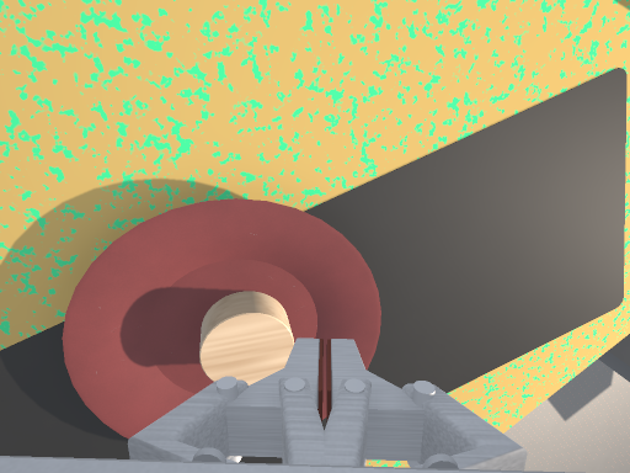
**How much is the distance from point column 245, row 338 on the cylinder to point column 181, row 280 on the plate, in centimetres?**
The distance is about 5 cm.

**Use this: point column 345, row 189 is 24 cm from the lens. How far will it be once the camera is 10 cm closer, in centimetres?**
That comes to 14 cm.

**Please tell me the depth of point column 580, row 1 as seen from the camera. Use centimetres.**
That's 23 cm.

